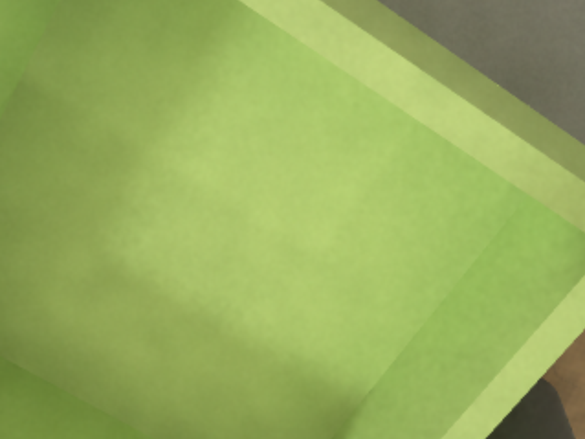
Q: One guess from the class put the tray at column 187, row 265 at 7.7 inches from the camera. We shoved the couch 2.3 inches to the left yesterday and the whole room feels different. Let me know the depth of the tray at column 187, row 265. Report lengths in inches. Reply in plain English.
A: The tray at column 187, row 265 is at a depth of 7.5 inches.
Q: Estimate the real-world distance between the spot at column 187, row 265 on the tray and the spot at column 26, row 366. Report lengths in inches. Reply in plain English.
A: The segment joining the spot at column 187, row 265 on the tray and the spot at column 26, row 366 has a length of 1.9 inches.
